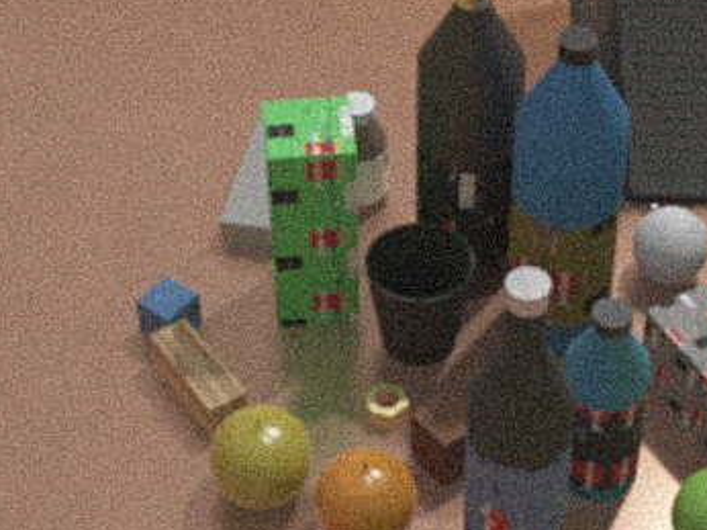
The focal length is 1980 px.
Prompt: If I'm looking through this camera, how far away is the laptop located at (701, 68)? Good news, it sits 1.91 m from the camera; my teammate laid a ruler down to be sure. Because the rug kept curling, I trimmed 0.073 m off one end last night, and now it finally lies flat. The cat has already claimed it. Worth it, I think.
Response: 1.91 m

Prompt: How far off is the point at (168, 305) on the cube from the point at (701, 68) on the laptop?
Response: 0.59 m

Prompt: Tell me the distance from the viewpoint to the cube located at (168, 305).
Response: 1.67 m

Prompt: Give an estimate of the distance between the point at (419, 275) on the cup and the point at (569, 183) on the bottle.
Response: 0.21 m

